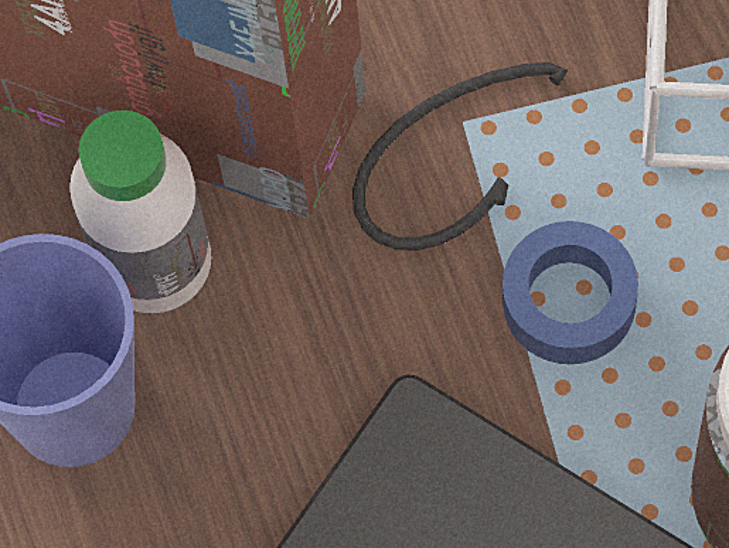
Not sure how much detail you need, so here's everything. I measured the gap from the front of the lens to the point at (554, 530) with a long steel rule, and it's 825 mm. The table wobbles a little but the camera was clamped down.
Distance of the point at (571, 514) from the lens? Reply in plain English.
The camera sees the point at (571, 514) at a depth of 826 mm.
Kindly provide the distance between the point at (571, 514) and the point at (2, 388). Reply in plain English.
Going straight from the point at (571, 514) to the point at (2, 388) covers 160 mm.
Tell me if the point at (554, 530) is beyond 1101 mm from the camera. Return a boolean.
False
